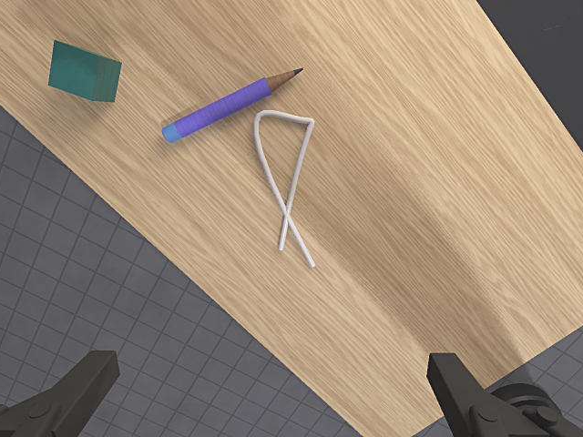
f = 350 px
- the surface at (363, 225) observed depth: 14.1 inches.
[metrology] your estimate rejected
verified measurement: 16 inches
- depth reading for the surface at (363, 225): 16 inches.
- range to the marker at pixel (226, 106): 14.1 inches.
